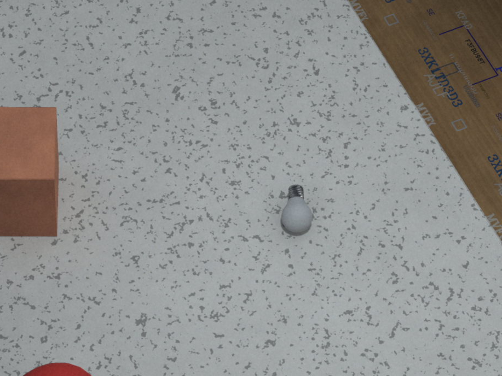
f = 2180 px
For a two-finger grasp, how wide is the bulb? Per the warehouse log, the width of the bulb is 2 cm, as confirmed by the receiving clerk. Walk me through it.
Actual size ≈ 2.0 cm (from the question)
There's nothing to calculate: the width is 2.0 cm.
